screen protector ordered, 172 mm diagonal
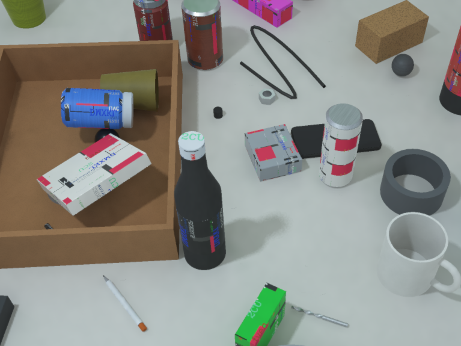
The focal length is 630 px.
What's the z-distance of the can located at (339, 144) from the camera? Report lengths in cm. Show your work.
True size ≈ 5.1 cm
Edge pixels: (323, 142), (357, 148)
Size in the image = √((357 − 323)² + (148 − 142)²) = 35 px
Distance from the camera = focal length × true size ÷ size in the image = 630 × 5.1 ÷ 35 = 91.8 cm
